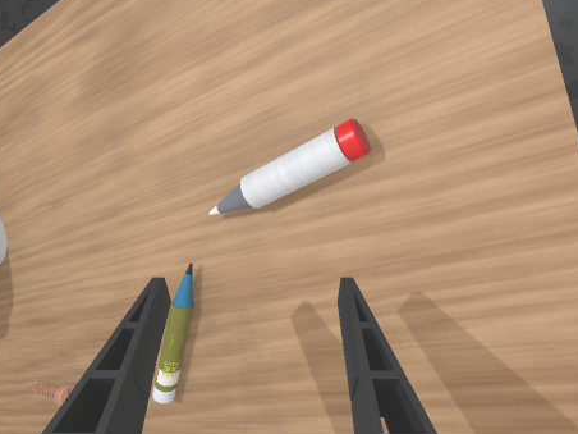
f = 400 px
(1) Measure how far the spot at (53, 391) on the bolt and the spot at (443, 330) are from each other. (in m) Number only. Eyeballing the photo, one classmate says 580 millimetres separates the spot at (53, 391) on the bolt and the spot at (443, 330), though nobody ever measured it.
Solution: 0.27
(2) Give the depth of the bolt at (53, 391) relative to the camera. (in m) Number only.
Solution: 0.283
